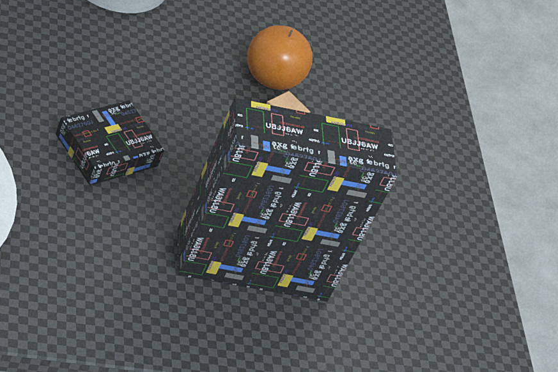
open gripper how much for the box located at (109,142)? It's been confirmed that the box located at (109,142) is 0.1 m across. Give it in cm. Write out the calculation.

Physical size ≈ 10.0 cm, as given
So the width is 10.0 cm.
